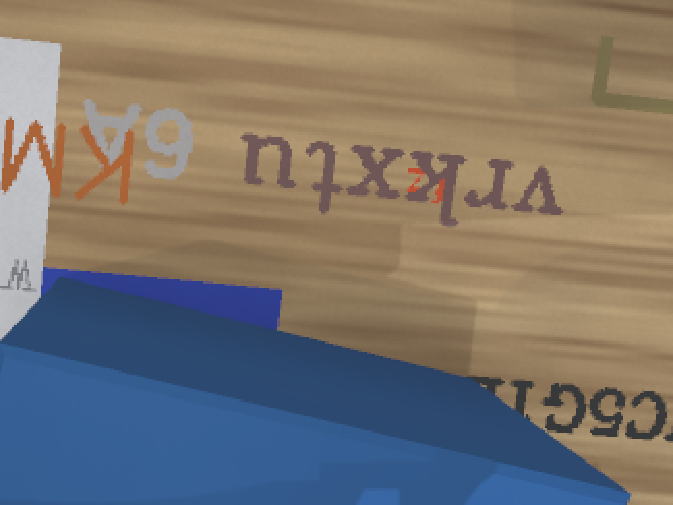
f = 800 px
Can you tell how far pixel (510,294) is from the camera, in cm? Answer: About 19.1 centimetres
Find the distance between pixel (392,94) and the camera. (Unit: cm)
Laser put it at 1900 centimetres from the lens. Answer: I think there's been a mix-up: it looks like 18 centimetres, not 1900 centimetres.
